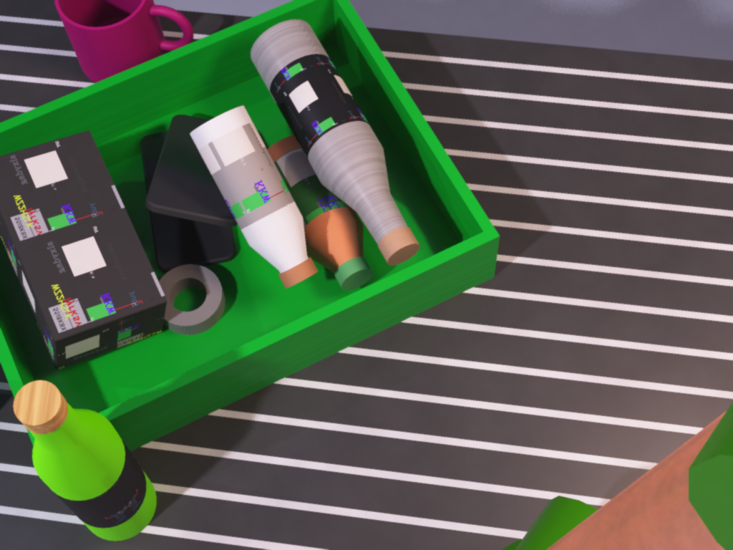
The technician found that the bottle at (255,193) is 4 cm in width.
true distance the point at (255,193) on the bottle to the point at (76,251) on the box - 13 cm
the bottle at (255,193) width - 4 cm
